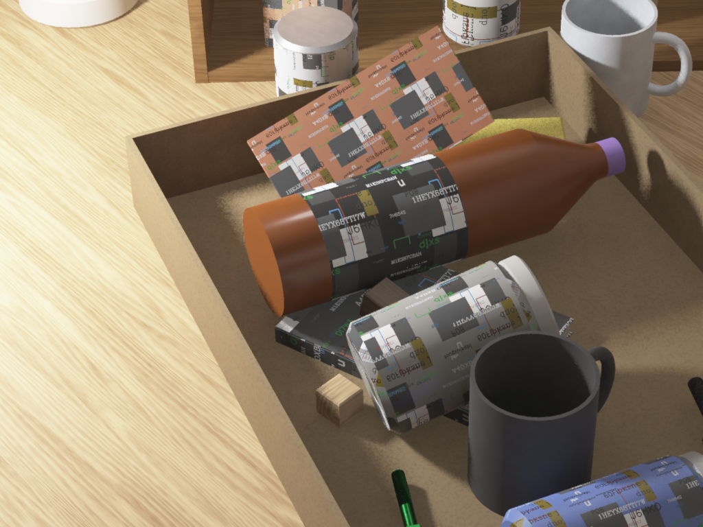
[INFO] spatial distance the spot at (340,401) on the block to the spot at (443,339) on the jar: 0.3 feet
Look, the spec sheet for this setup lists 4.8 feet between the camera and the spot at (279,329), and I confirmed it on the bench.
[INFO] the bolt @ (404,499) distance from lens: 4.3 feet
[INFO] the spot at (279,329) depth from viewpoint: 4.8 feet
